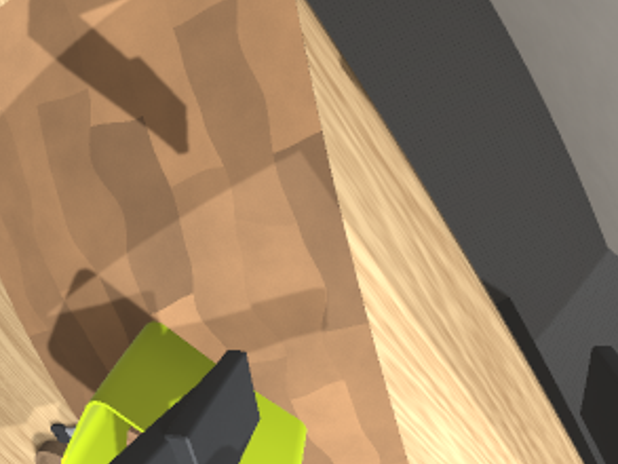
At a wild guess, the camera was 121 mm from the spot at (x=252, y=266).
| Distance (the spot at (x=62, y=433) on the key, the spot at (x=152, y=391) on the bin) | 172 mm. |
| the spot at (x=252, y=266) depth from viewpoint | 230 mm. |
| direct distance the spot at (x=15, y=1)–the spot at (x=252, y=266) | 211 mm. |
